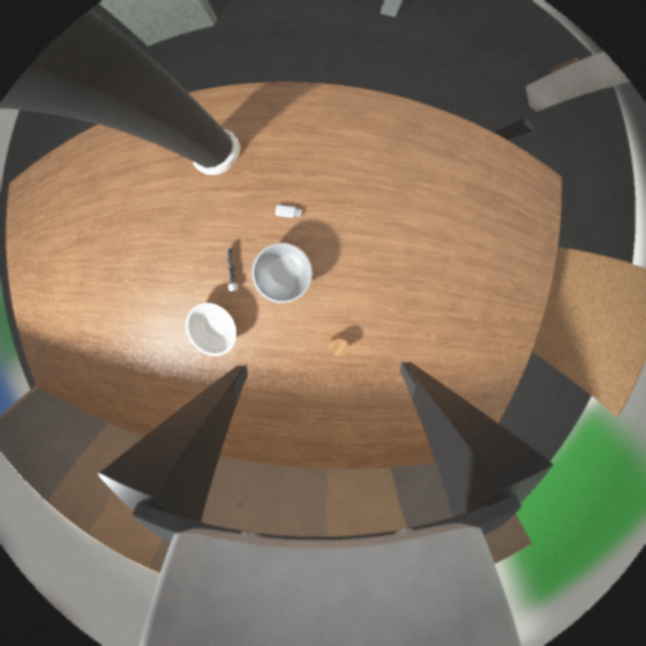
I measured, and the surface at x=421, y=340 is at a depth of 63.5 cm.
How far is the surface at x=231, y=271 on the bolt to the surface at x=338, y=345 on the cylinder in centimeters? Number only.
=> 31.7
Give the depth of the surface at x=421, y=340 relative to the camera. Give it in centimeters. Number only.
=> 63.5
